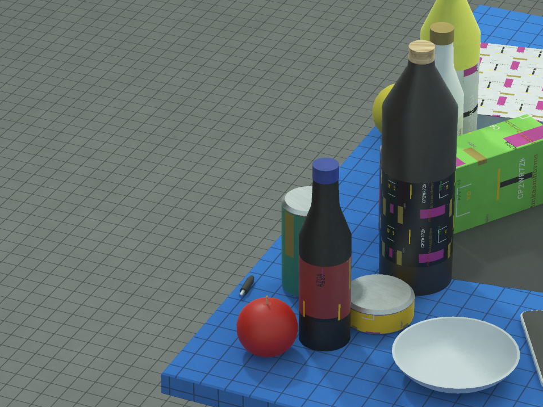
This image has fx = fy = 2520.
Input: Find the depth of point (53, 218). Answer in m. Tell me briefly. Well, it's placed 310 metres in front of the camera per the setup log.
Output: About 4.37 metres, going by the photo. Is 310 metres a typo?
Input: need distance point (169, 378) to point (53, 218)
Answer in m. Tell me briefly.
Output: roughly 1.55 metres
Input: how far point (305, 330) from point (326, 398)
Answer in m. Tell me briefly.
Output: Roughly 0.11 metres in a straight line.
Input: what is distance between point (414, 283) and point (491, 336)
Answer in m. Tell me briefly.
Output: Close to 0.14 metres.
